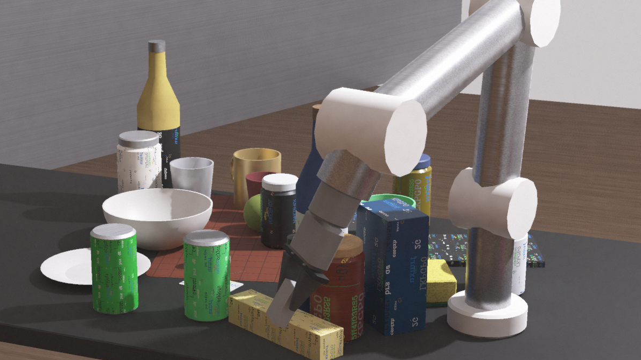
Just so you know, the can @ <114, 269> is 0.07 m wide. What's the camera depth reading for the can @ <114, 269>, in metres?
2.13 m
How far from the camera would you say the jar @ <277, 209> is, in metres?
2.43 m
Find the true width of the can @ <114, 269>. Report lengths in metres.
0.07 m
